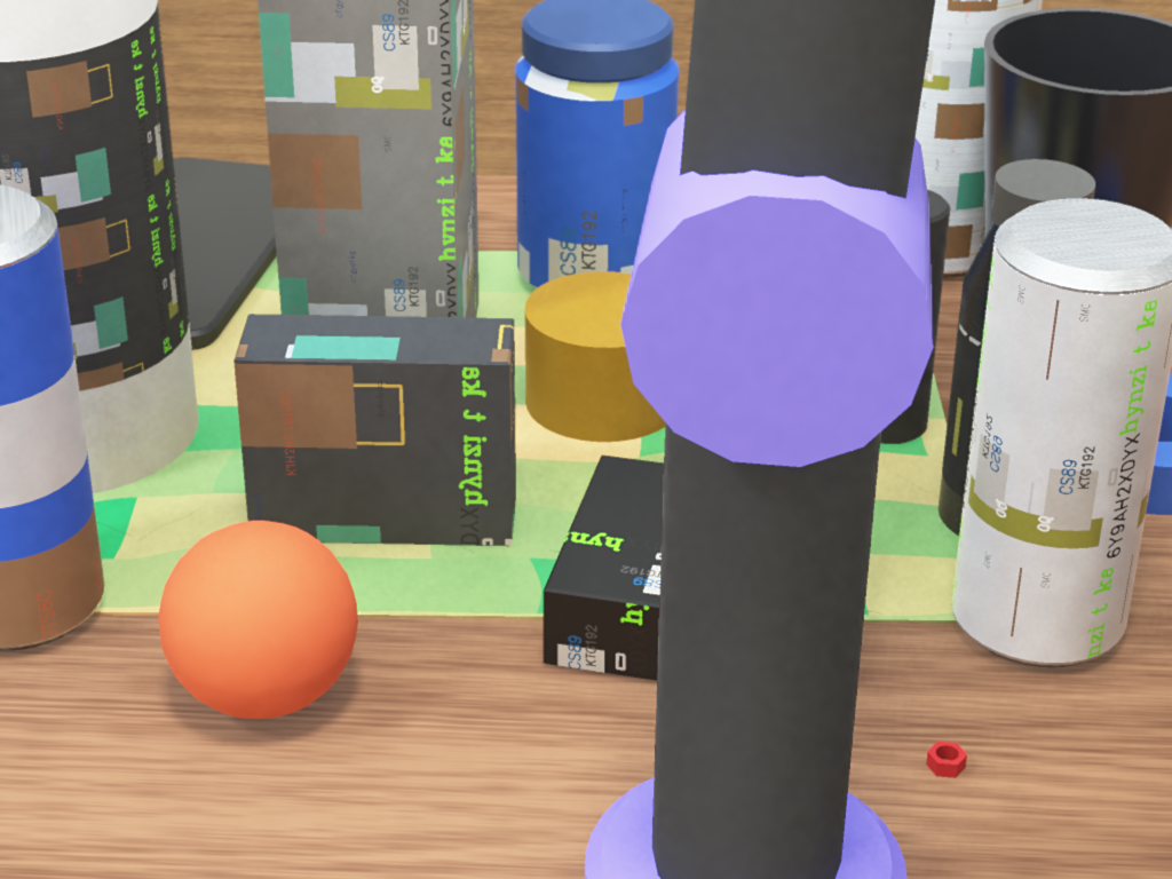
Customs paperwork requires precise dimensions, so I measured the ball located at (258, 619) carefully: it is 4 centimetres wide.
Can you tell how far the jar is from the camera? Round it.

58 centimetres

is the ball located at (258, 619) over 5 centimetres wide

Nope

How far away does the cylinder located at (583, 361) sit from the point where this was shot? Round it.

54 centimetres

